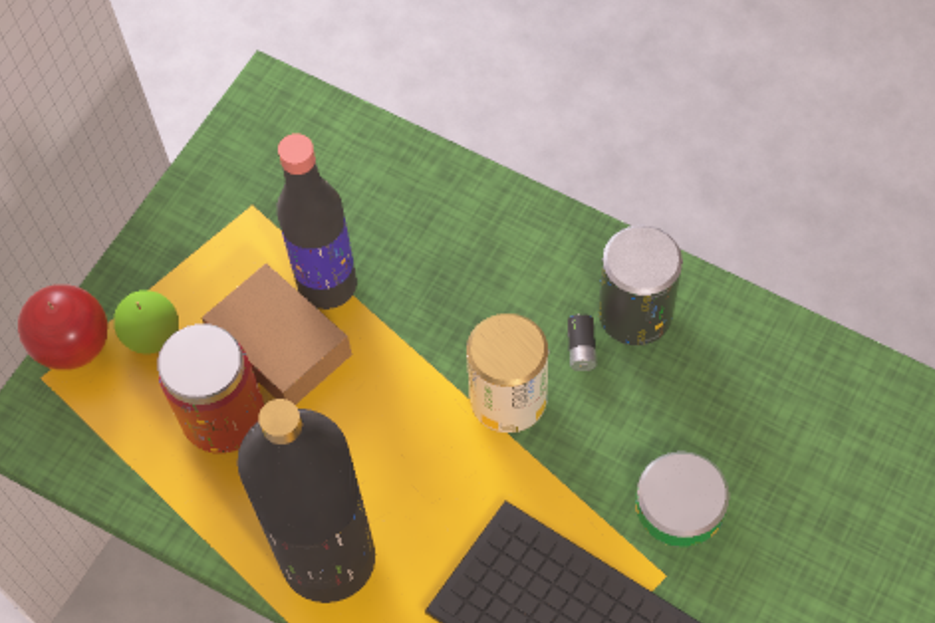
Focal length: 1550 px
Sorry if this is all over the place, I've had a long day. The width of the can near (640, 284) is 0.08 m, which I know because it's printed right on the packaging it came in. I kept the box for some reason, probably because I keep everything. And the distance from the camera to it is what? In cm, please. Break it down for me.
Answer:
Actual size ≈ 8.0 cm (from the question)
Edges: (602, 282), (677, 289)
Size in pixels = sqrt((677 - 602)^2 + (289 - 282)^2) = 75 px
Distance from the camera = focal length * actual size / size in pixels = 1550 * 8.0 / 75 = 165.3 cm
